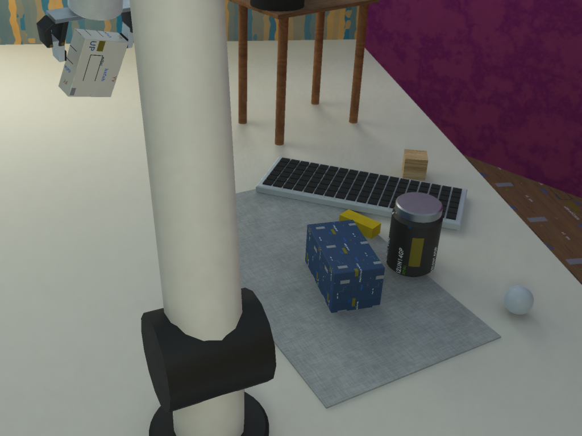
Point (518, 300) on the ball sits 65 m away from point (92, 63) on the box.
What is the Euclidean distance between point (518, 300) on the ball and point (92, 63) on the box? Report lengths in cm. 65 m can't be right. It looks like about 65 cm.
